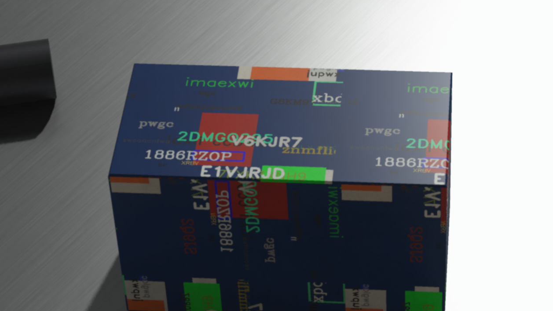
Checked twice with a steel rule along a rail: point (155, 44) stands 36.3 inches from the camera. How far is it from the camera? 36.3 inches
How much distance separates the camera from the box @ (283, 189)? 29.3 inches
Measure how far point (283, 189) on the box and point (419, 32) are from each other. 7.8 inches
